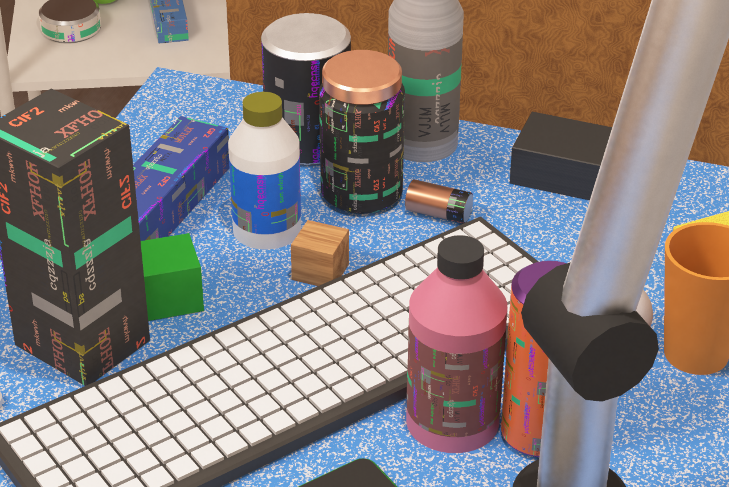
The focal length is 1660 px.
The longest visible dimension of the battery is 54 millimetres.
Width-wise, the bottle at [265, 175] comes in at 54 millimetres.
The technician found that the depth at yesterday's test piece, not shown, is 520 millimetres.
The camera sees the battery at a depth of 1329 millimetres.
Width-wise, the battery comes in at 26 millimetres.
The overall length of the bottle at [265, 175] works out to 127 millimetres.
